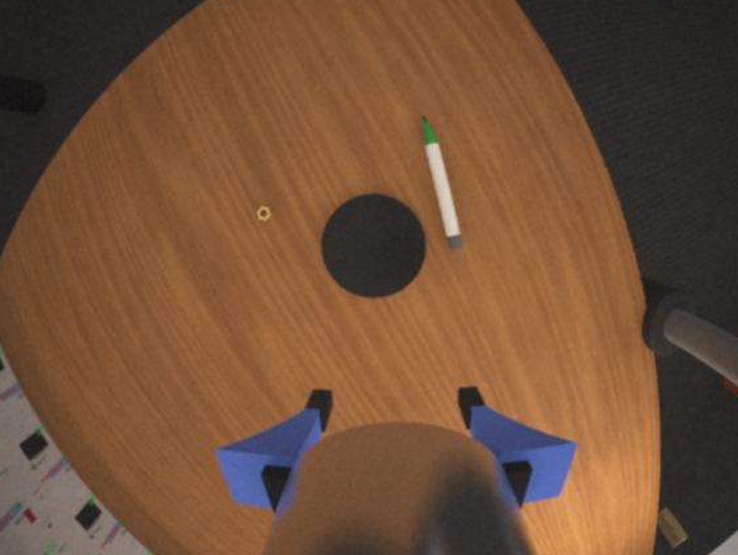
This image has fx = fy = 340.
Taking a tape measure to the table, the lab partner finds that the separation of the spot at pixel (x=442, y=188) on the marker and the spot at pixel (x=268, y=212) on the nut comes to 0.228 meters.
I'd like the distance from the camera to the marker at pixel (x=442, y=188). 0.401 meters
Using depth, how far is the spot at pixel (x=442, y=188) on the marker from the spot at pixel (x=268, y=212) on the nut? 0.228 meters
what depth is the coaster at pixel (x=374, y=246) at 0.435 meters
